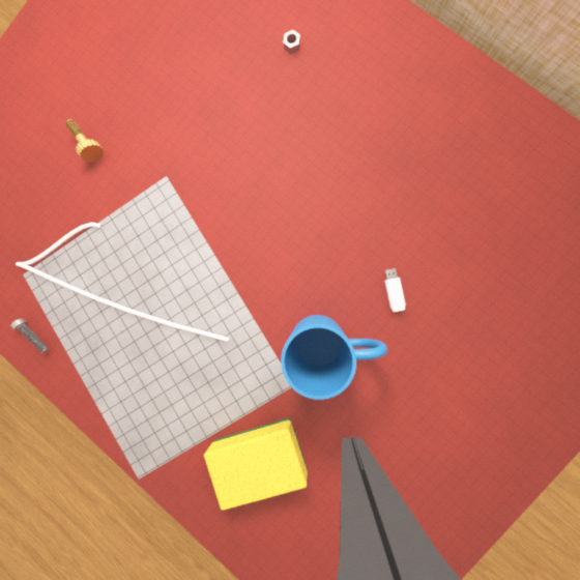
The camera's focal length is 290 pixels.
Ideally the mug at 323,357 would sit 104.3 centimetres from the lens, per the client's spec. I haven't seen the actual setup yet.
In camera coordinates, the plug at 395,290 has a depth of 34.1 centimetres.
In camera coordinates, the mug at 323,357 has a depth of 35.3 centimetres.
